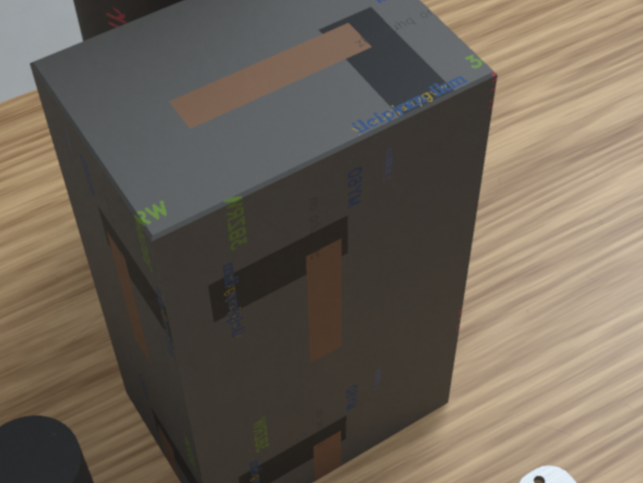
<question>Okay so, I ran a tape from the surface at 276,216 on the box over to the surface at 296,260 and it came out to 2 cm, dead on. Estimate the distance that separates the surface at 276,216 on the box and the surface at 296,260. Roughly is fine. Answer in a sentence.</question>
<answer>I'll go with the given 2 cm.</answer>
